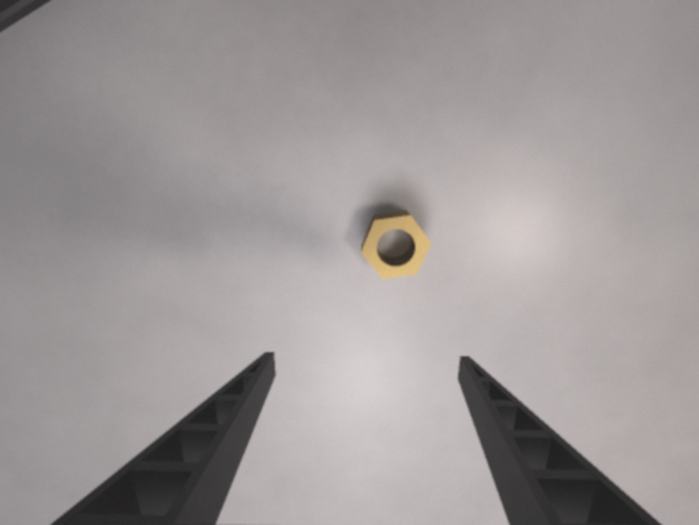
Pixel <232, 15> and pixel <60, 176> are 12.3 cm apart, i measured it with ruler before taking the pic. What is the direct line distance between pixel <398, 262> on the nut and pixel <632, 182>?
13.5 cm
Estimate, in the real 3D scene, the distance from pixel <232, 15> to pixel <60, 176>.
12.3 cm
